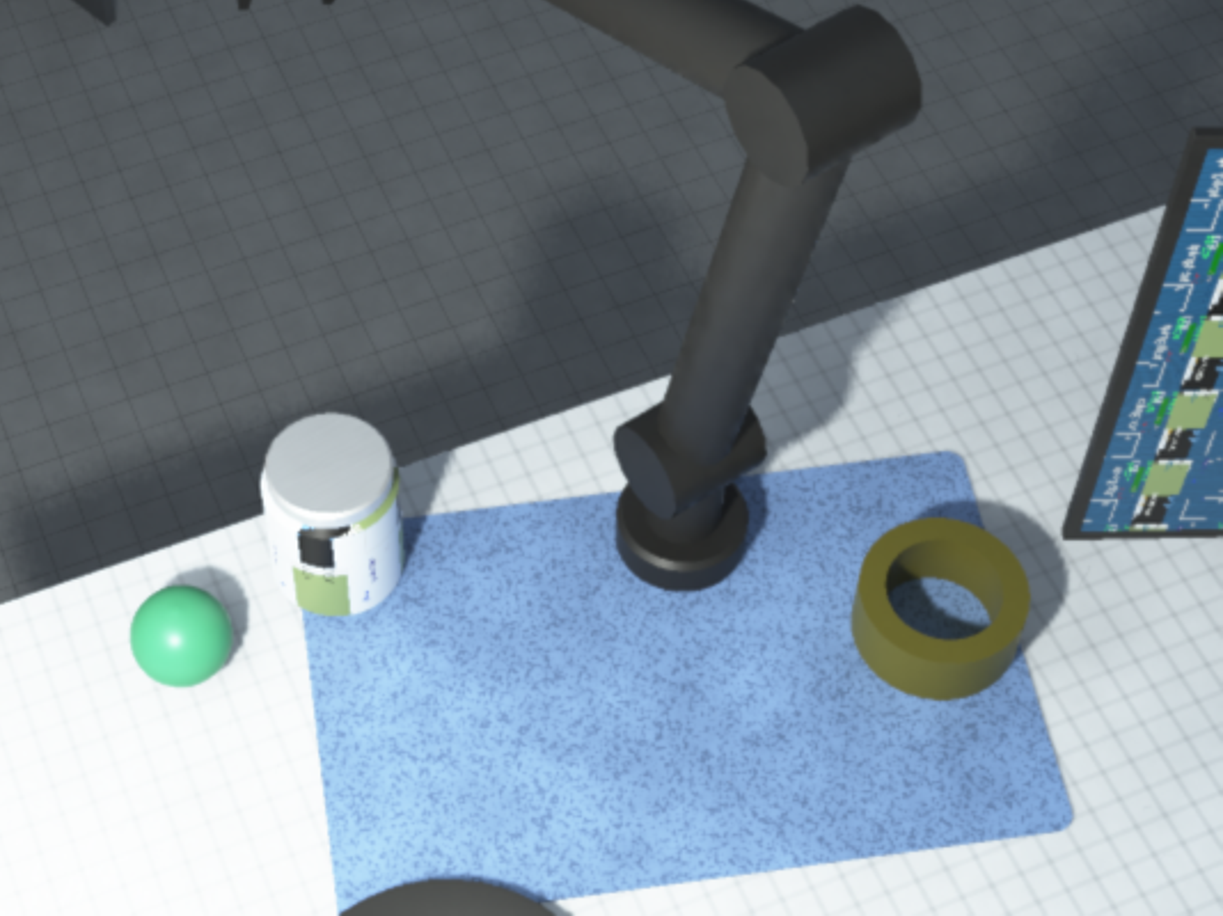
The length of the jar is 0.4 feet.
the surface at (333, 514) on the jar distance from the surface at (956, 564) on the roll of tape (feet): 1.2
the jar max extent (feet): 0.4
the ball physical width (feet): 0.2
